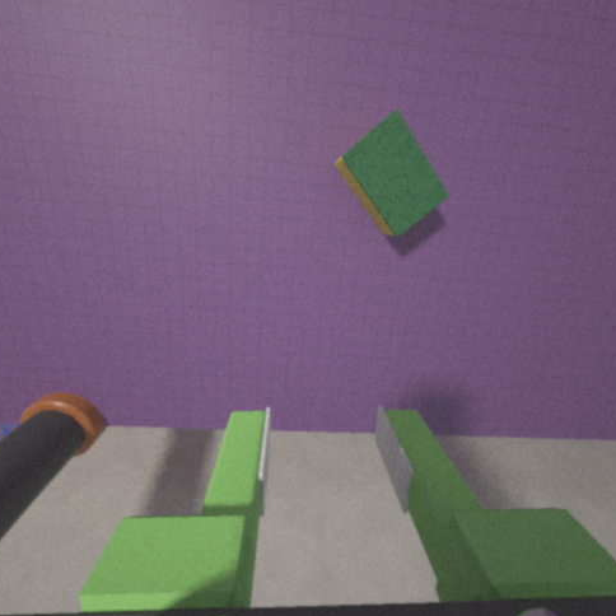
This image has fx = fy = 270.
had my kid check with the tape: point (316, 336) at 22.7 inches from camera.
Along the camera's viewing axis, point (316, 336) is 22.7 inches out.
